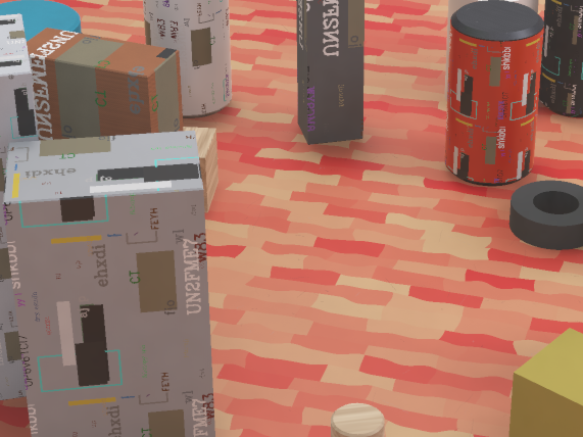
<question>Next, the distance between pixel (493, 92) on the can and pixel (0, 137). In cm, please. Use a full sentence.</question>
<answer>A string stretched from pixel (493, 92) on the can to pixel (0, 137) would measure 38.7 cm.</answer>
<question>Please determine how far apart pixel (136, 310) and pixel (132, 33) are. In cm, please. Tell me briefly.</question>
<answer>The Euclidean distance from pixel (136, 310) to pixel (132, 33) measures 58.8 cm.</answer>
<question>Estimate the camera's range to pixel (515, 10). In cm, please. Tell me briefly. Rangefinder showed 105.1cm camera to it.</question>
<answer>The distance from the camera to pixel (515, 10) is 105.1 cm.</answer>
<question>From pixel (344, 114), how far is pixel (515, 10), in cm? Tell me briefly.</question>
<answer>From pixel (344, 114) to pixel (515, 10) it is 15.9 cm.</answer>
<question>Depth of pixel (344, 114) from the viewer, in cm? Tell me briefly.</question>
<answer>Pixel (344, 114) is at a depth of 113.2 cm.</answer>
